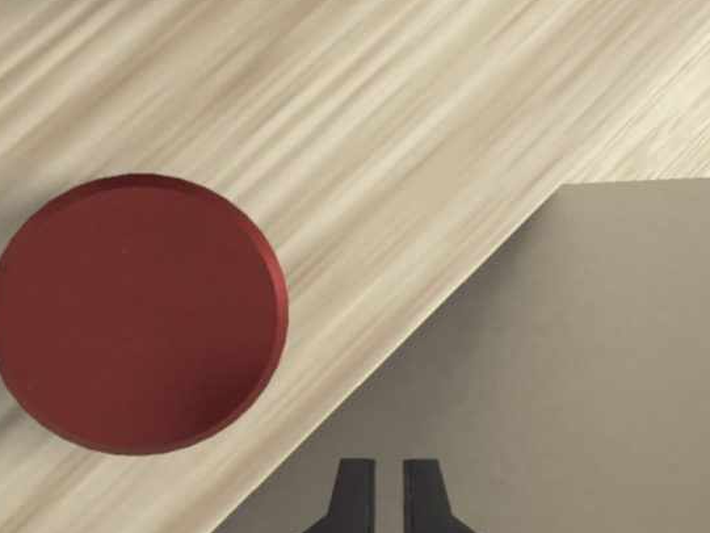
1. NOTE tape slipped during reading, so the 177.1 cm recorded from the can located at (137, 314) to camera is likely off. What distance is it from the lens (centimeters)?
18.2 cm
